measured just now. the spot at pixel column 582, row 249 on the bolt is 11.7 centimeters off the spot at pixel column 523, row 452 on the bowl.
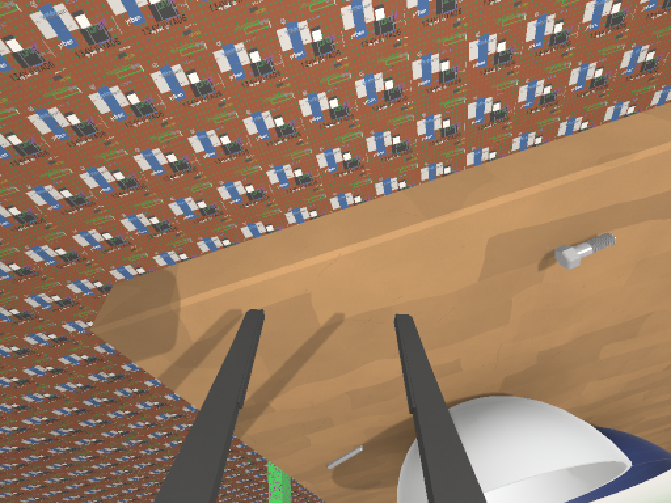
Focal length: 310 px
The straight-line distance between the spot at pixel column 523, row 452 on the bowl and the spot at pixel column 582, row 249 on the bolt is 11.7 centimeters.
